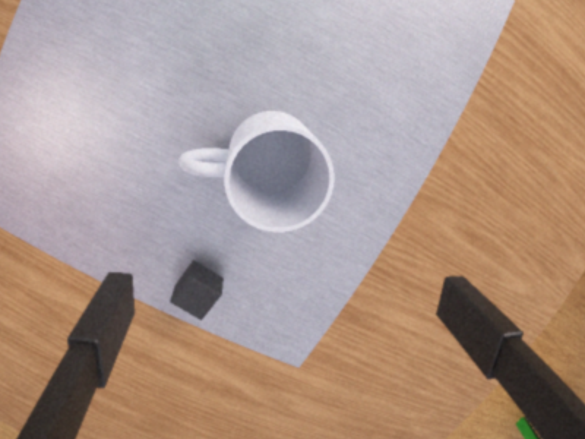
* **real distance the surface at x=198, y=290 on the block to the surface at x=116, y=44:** 9 in
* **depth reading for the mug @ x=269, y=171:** 14.7 in
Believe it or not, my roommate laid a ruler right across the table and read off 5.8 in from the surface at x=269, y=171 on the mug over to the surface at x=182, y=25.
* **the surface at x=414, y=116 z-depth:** 14.7 in
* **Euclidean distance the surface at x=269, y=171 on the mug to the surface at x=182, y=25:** 5.8 in
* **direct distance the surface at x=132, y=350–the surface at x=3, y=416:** 10.3 in
